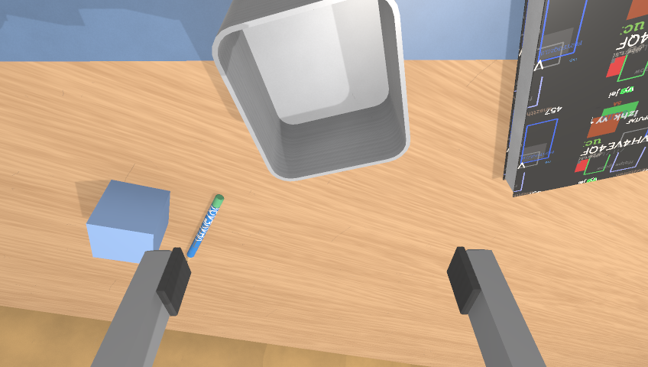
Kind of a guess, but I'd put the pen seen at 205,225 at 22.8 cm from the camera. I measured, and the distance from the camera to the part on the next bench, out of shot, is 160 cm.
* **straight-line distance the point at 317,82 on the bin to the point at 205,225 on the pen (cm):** 18.9
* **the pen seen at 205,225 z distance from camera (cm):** 33.7
